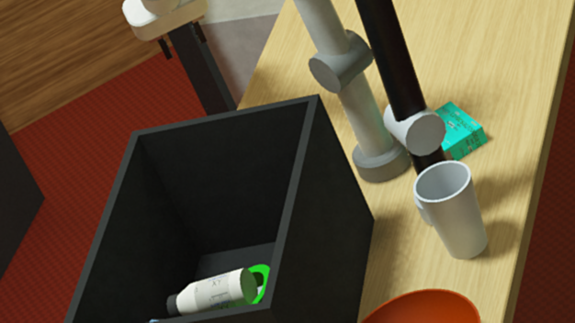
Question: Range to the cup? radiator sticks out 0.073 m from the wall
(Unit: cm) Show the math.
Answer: Physical span ~ 6.4 cm
Endpoints: (428, 217), (477, 204)
Apparent span = sqrt((477 - 428)**2 + (217 - 204)**2) = 51 px
Focal length ~ 1770 px
Depth = focal length * physical span / apparent span = 1770 * 6.4 / 51 = 222.1 cm
